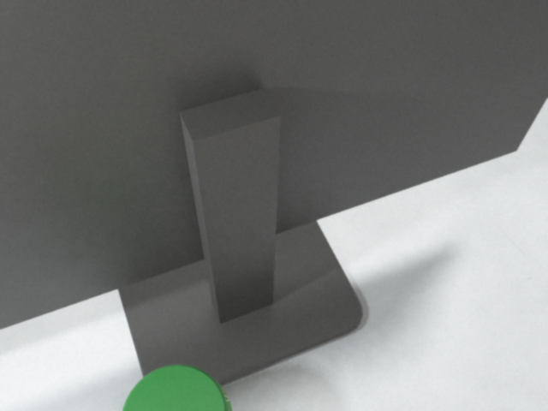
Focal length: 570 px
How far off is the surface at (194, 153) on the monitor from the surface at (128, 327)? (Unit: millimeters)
275 mm.
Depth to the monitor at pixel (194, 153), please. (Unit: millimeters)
337 mm.
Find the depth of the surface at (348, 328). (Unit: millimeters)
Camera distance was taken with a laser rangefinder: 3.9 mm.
Roughly 552 mm. The 3.9 mm figure must have the wrong number or unit.
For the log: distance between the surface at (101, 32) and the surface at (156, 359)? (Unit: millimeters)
340 mm.
